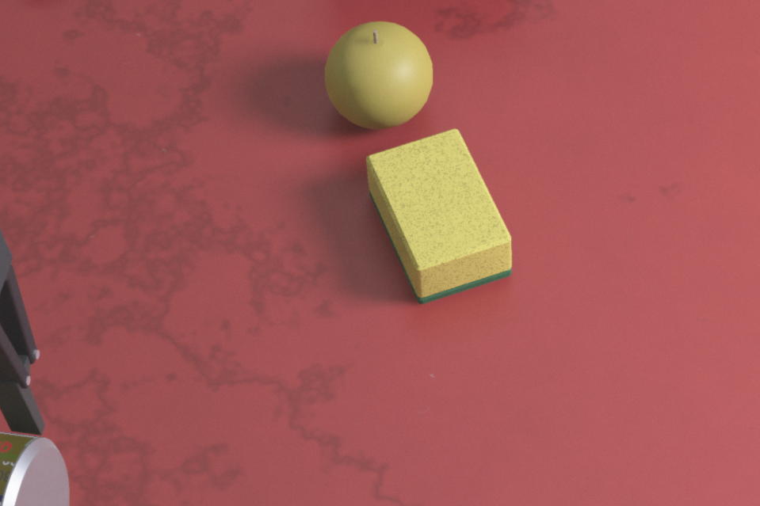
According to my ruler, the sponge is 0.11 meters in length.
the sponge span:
0.11 meters
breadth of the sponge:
0.07 meters
